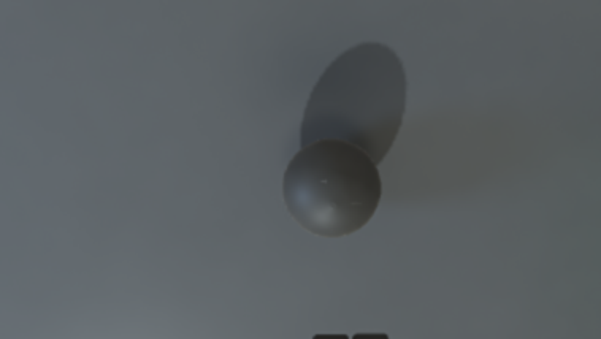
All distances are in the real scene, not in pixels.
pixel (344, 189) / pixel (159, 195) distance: 0.087 m
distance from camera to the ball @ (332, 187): 0.279 m
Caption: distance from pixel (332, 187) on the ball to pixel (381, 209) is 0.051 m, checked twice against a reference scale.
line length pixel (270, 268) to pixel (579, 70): 0.158 m
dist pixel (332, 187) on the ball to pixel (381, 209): 0.051 m
